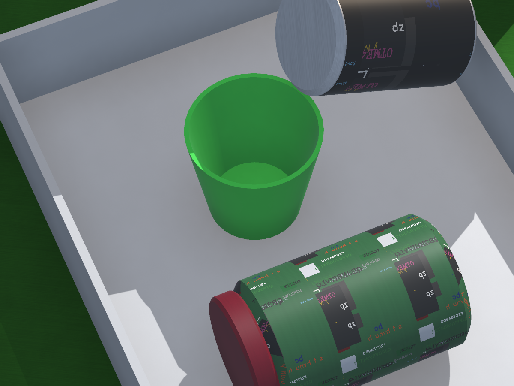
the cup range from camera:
125.1cm
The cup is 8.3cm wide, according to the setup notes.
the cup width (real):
8.3cm
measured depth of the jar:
110.5cm
